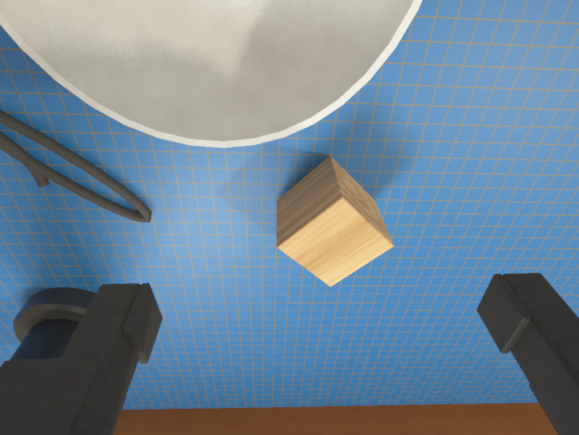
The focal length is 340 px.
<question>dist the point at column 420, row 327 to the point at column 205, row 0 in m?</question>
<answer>Just about 0.32 m.</answer>
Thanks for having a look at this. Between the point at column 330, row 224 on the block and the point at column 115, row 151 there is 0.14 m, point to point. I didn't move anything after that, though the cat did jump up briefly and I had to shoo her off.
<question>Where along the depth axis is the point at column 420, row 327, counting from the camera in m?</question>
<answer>Depth: 0.33 m.</answer>
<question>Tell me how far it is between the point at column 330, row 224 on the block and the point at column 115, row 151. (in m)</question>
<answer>It comes to 0.14 m.</answer>
